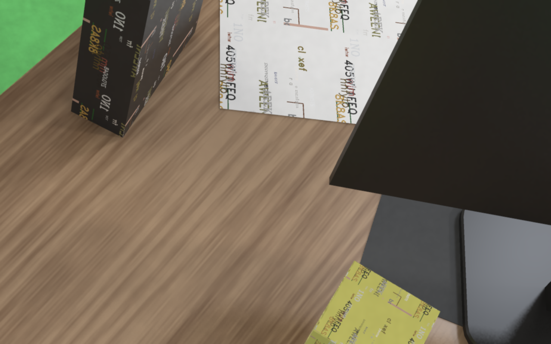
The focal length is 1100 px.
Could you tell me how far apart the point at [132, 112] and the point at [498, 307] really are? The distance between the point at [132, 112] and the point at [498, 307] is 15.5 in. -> 15.5 in.
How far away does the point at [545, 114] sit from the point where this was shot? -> 33.3 in.
